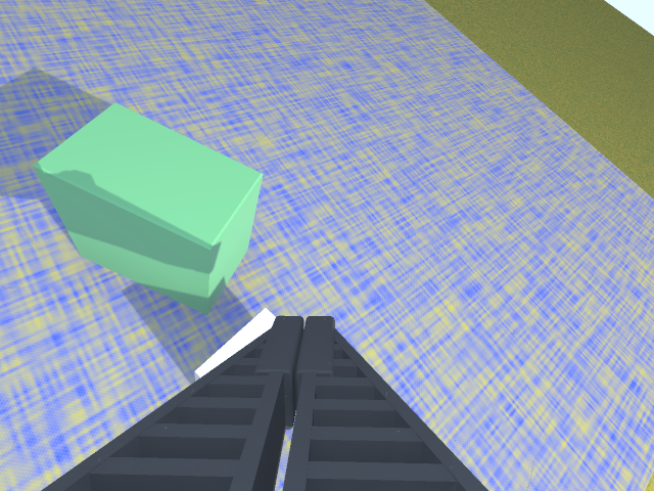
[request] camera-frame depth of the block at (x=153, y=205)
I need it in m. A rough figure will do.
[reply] 0.15 metres
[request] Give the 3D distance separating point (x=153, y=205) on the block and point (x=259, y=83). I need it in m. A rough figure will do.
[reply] 0.21 metres
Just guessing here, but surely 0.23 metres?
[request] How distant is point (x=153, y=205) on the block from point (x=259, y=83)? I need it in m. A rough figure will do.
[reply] 0.21 metres
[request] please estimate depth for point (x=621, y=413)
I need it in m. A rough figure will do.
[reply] 0.25 metres
